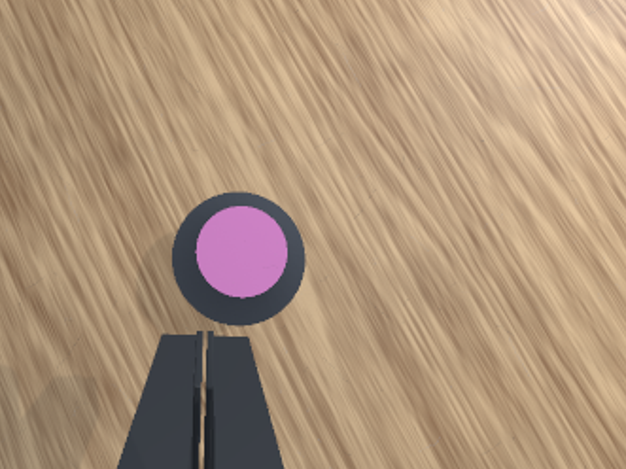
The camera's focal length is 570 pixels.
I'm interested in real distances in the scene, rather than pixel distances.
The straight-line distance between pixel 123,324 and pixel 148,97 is 0.121 m.
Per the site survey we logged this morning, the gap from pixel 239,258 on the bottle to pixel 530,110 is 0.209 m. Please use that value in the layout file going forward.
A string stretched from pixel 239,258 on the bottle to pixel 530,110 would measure 0.209 m.
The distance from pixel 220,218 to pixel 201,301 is 0.039 m.
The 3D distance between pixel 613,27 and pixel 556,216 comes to 0.112 m.
